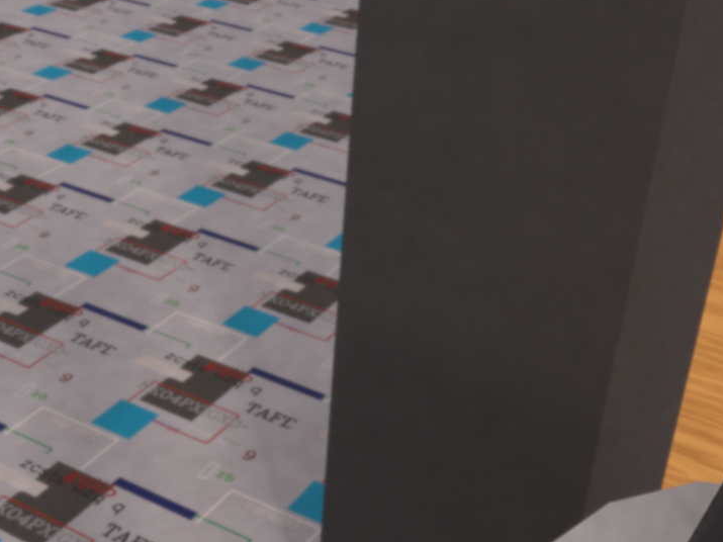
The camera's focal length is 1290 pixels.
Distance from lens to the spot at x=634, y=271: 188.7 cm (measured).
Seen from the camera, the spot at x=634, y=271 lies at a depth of 188.7 cm.
